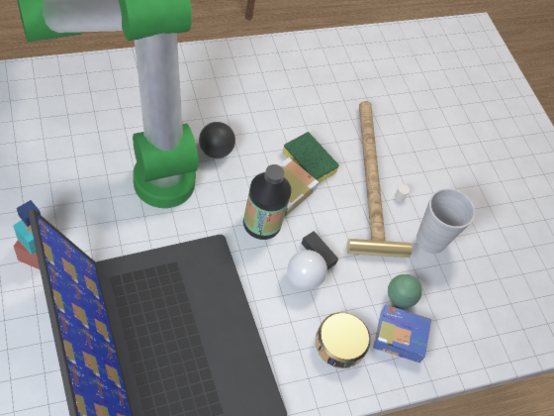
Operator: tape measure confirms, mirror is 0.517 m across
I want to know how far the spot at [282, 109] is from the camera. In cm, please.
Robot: 143
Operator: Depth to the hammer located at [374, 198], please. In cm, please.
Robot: 131.5
